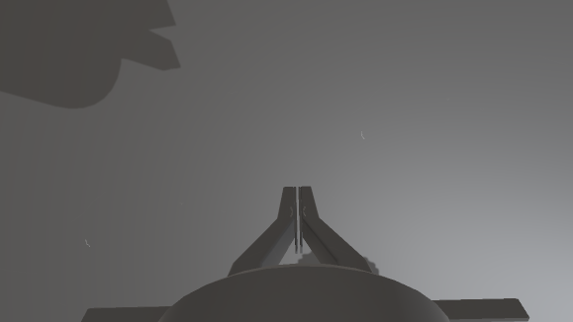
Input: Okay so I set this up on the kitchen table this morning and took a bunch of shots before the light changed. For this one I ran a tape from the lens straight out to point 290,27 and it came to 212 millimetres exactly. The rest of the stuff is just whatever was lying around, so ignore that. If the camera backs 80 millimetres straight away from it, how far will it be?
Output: Going by the figure you gave, it's 292 millimetres.
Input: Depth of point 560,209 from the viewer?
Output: The depth is 264 millimetres.
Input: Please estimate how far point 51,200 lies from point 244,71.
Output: 147 millimetres
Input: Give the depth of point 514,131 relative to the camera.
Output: That's 246 millimetres.
